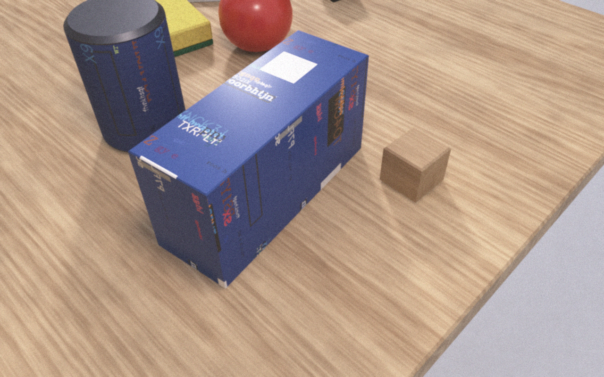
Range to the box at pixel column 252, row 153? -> 12.4 in
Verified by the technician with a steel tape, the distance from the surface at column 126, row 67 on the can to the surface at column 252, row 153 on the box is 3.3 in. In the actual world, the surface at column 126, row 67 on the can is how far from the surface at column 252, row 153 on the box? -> 3.3 in
